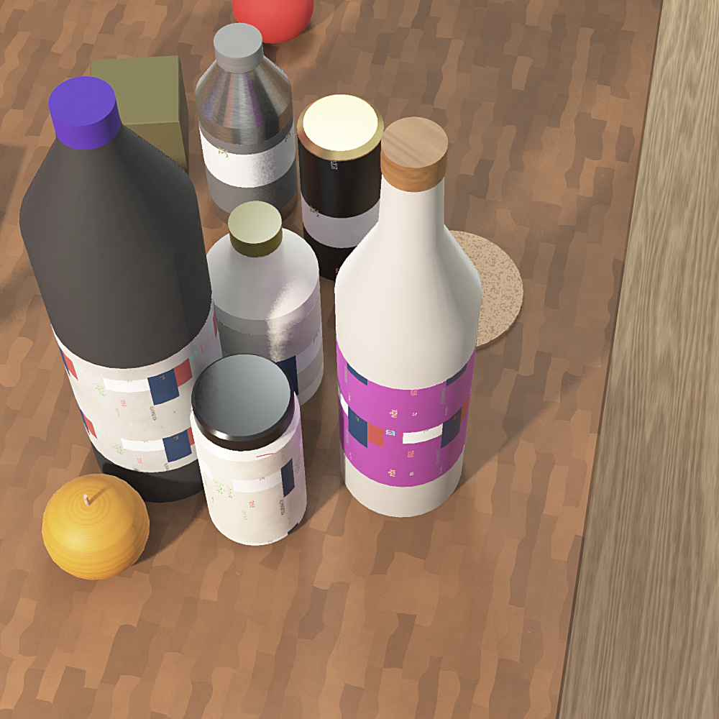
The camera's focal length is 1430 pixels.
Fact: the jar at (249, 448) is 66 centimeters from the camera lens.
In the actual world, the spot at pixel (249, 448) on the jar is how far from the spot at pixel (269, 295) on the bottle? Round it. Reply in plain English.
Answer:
The distance from the spot at pixel (249, 448) on the jar to the spot at pixel (269, 295) on the bottle is 9 centimeters.
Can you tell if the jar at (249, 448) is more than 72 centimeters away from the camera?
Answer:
No.
